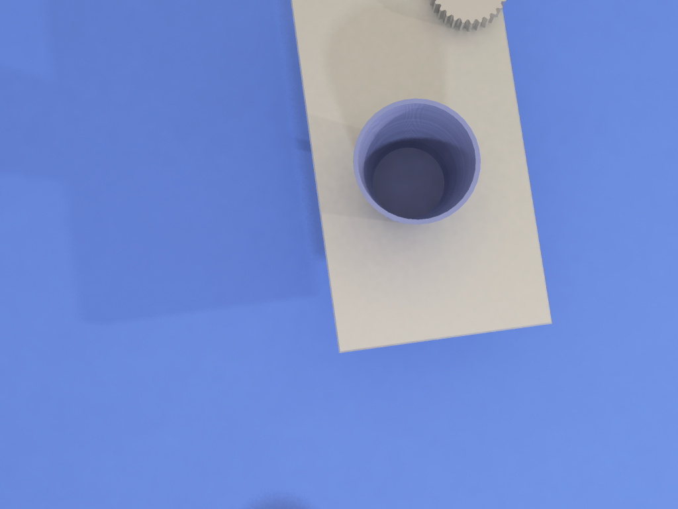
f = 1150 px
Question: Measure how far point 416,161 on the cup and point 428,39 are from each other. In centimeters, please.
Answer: ~8.7 centimeters

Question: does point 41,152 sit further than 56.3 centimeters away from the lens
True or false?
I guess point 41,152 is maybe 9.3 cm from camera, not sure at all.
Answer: True

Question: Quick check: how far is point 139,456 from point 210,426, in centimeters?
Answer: ~5.7 centimeters

